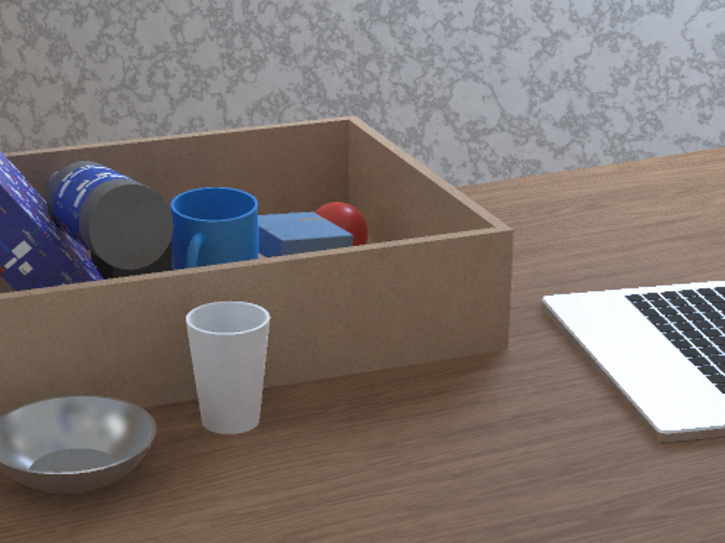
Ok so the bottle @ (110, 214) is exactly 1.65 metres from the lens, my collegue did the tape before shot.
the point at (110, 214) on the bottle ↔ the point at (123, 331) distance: 0.13 metres
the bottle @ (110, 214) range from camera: 1.65 metres
